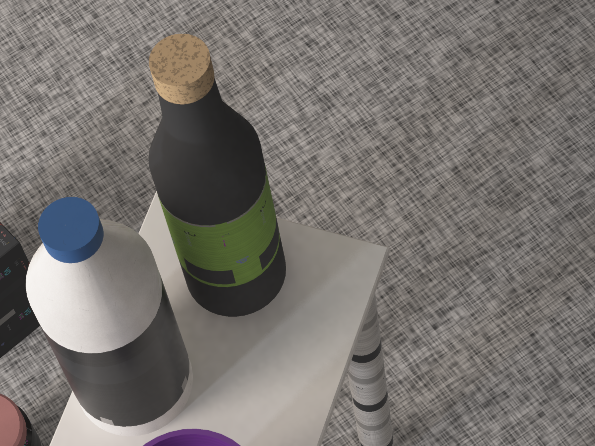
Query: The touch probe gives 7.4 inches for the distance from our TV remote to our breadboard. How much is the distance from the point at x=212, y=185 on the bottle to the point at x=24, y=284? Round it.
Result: 17 inches
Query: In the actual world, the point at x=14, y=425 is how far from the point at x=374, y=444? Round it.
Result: 10 inches
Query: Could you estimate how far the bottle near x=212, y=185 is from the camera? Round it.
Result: 39 inches
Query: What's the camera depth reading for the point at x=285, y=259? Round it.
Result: 44 inches
